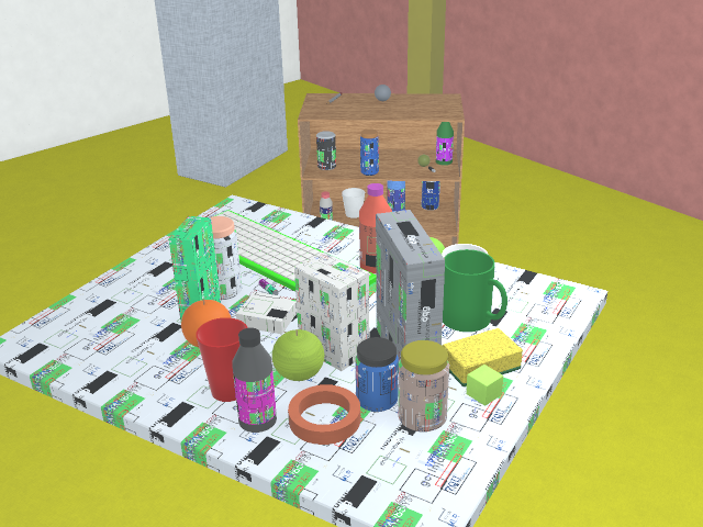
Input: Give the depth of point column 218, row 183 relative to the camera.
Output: 380.7 cm, roughly.
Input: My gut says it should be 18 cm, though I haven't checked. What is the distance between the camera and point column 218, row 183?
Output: That's 380.7 cm.
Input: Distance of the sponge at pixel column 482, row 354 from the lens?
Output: Maybe 129.9 cm.
